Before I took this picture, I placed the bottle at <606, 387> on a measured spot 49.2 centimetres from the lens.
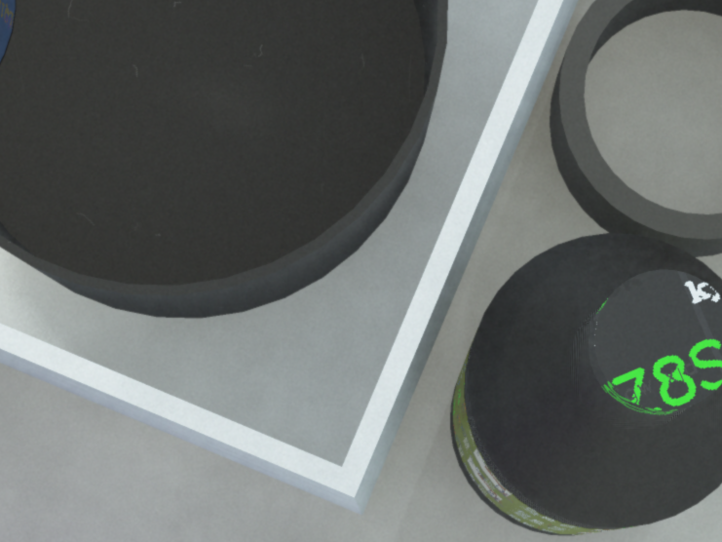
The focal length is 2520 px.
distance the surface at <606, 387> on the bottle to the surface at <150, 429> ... 28.7 centimetres.
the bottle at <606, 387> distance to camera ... 49.2 centimetres.
